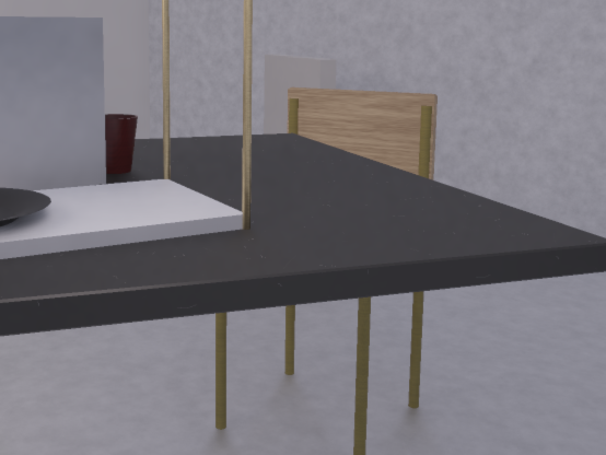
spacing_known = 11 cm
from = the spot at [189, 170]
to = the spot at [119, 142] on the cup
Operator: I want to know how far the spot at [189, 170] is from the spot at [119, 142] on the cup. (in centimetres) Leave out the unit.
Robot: 11
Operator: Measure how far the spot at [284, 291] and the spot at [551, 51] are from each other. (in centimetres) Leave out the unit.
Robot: 341.5
